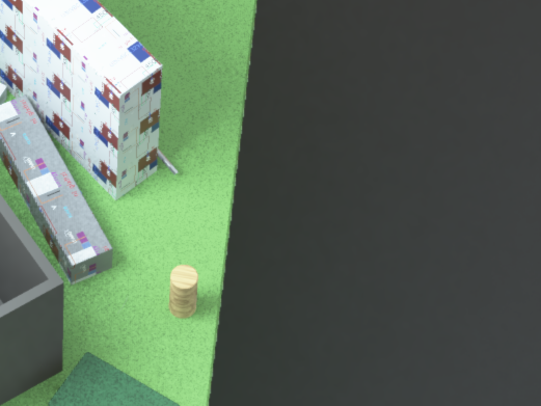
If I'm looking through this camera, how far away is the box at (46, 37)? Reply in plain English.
It's about 3.87 metres away.
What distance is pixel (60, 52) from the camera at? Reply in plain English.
It's 3.87 metres away.
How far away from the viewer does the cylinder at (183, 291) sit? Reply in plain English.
It's roughly 3.87 metres from the lens.
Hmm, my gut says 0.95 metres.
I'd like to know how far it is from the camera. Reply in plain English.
Roughly 3.87 metres.
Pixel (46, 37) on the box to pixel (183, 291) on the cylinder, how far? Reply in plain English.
My estimate is 0.27 metres.
